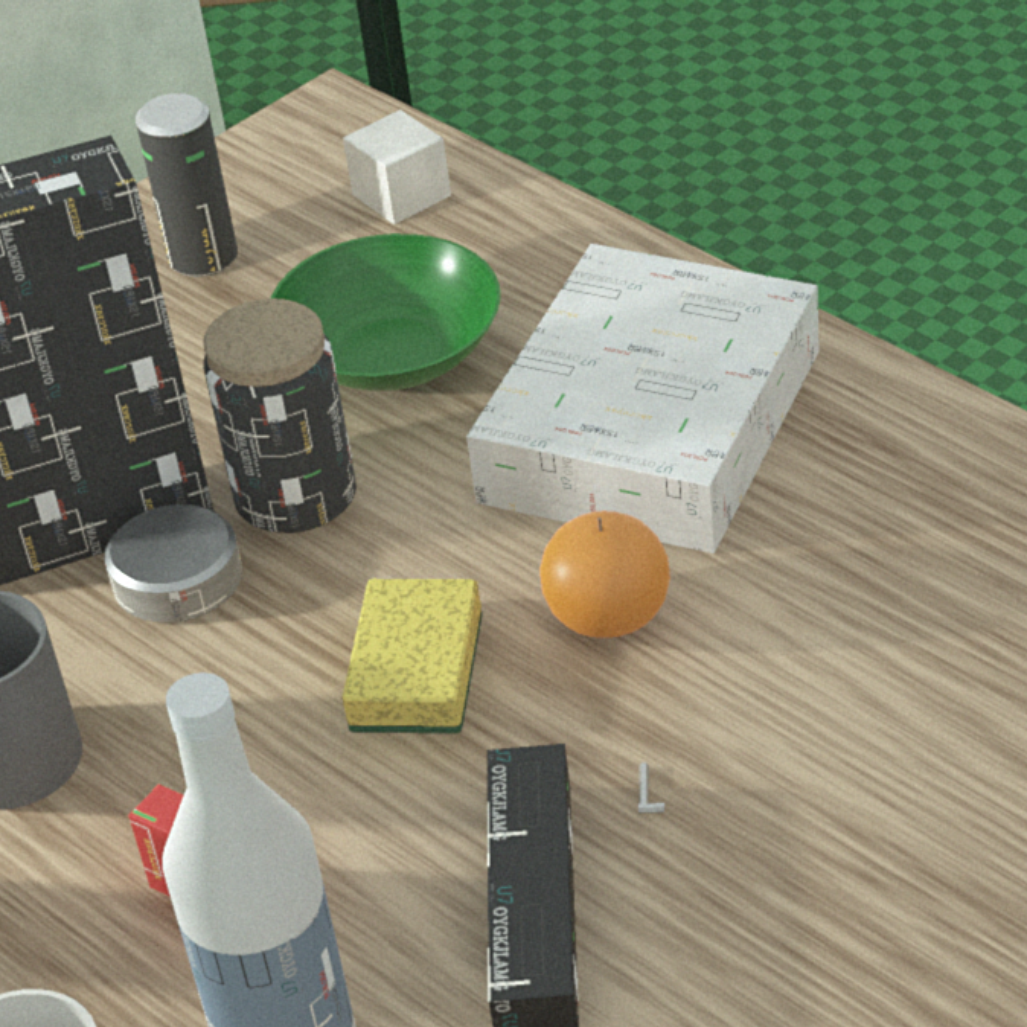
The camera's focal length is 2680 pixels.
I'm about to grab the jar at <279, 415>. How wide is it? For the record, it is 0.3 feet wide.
0.3 feet
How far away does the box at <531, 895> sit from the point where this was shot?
approximately 5.6 feet
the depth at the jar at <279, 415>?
approximately 6.4 feet
